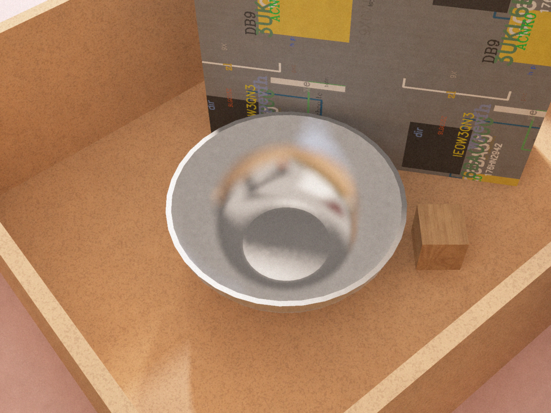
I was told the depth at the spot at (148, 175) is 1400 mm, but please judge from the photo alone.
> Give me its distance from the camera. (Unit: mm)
508
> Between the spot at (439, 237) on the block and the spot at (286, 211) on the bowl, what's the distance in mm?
100
